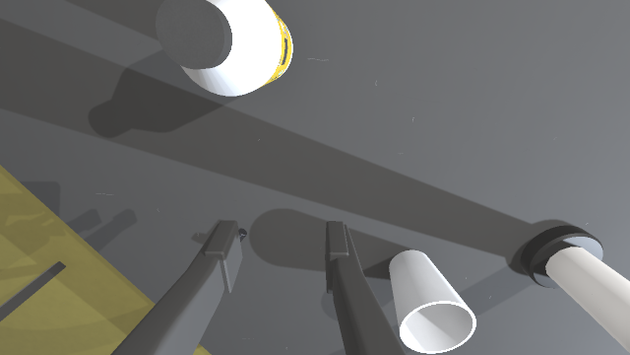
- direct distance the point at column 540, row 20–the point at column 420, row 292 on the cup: 293 millimetres
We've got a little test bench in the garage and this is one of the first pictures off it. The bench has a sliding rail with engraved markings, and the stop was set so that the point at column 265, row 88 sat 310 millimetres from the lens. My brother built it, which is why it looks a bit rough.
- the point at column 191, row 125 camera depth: 327 millimetres
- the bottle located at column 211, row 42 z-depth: 133 millimetres
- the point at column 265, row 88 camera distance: 310 millimetres
